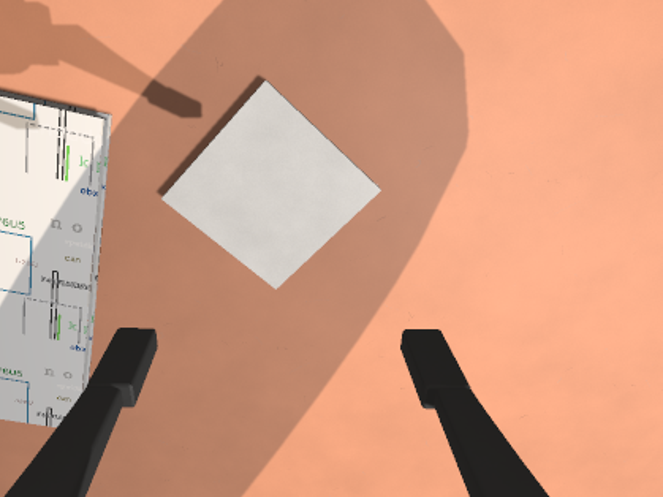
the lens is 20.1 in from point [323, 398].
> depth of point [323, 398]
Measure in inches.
20.1 in
